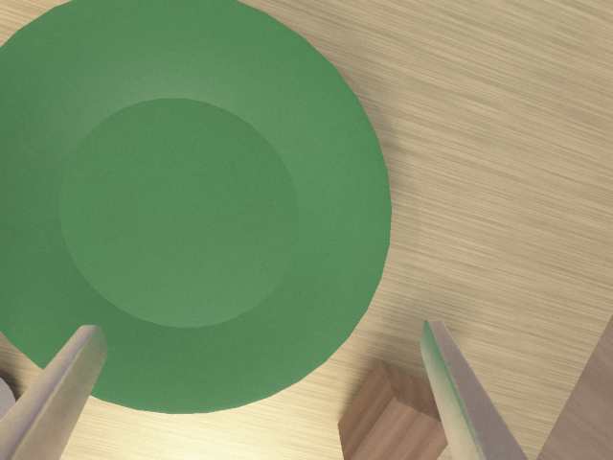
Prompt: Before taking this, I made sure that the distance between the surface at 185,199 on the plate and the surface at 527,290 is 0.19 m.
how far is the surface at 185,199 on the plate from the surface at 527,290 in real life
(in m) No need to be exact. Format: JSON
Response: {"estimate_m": 0.19}

